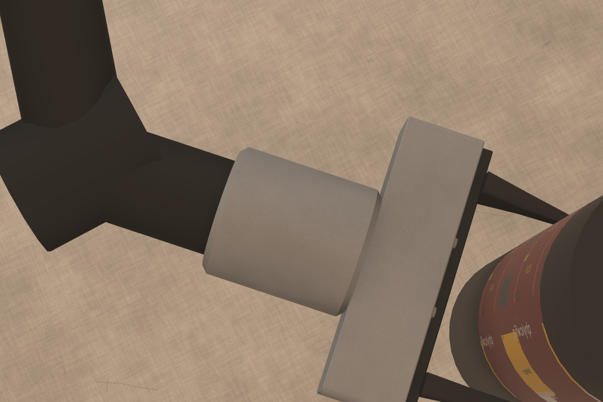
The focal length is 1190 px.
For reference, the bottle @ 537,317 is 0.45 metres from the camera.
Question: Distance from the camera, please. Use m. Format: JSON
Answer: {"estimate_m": 0.45}

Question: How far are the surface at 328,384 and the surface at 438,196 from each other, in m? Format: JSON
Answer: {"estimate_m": 0.1}

